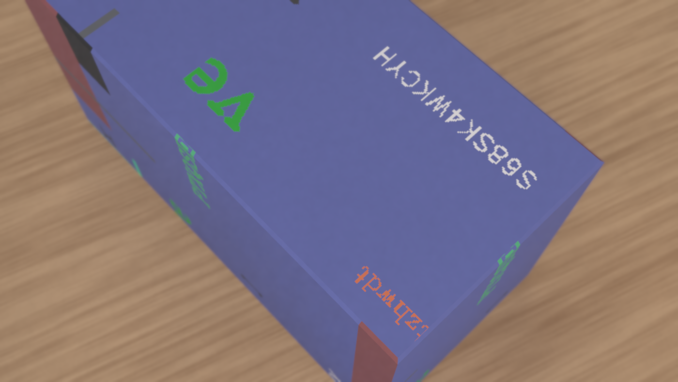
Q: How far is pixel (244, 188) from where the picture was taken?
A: about 171mm
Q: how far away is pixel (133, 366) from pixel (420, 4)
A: about 150mm
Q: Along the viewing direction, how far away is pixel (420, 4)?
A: about 283mm
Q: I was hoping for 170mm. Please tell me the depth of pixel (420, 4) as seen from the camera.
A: about 283mm
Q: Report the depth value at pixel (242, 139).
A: about 176mm
